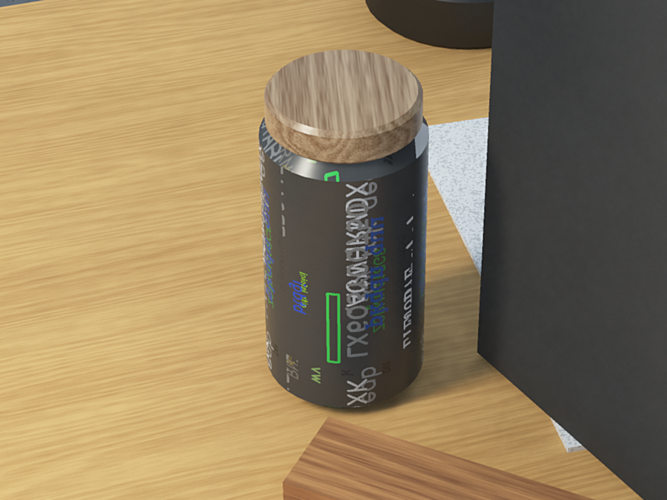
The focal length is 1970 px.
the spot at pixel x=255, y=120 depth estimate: 994mm
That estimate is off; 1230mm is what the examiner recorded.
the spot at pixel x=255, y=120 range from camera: 1230mm
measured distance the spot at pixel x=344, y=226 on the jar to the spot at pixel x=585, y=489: 179mm
